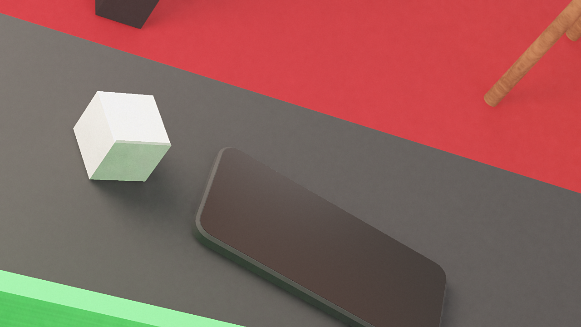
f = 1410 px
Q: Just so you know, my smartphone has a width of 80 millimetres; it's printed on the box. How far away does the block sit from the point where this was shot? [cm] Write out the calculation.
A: Actual span ≈ 5.0 cm
Opposite edges: (75, 134), (168, 138)
Apparent span = √((168 − 75)² + (138 − 134)²) = 93 px
Depth = focal length × actual span / apparent span = 1410 × 5.0 / 93 = 75.8 cm
